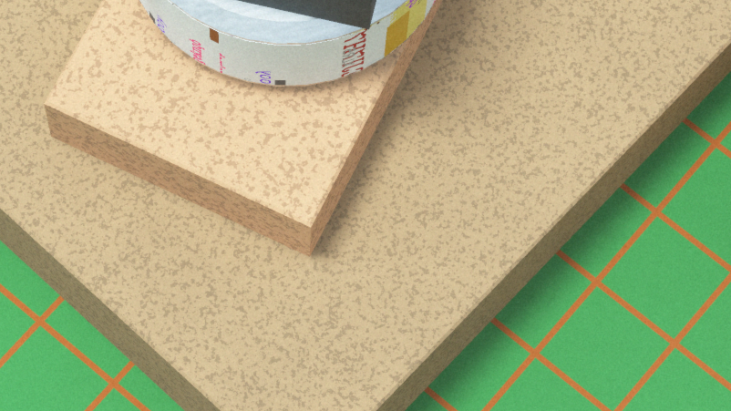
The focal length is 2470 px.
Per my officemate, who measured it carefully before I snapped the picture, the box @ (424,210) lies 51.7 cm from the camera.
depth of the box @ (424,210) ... 51.7 cm
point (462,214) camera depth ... 51.7 cm
